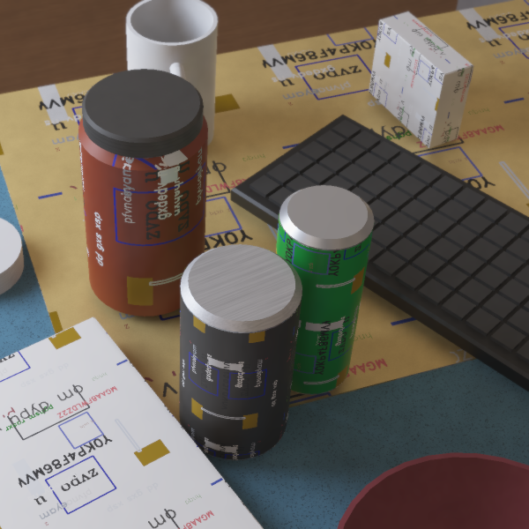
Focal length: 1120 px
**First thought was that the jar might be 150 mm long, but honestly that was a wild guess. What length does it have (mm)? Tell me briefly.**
Around 162 mm, longest side.

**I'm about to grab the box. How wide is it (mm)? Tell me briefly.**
Roughly 92 mm.

